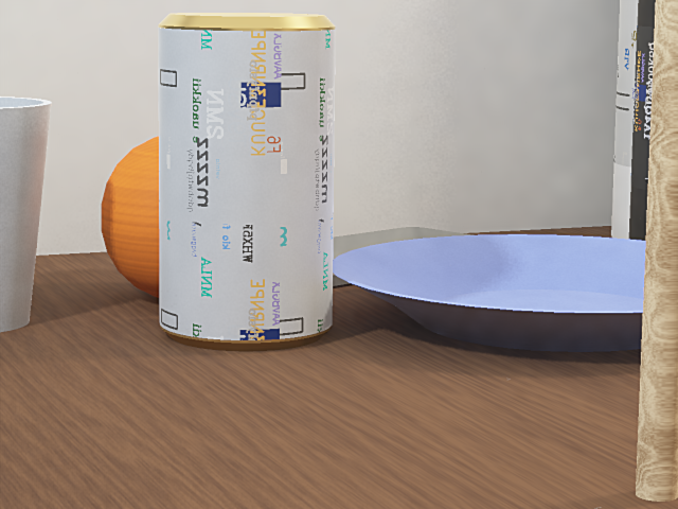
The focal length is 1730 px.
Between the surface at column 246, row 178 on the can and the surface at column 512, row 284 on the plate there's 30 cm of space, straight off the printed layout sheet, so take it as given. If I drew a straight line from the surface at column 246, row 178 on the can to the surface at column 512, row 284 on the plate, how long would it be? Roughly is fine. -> 30 cm
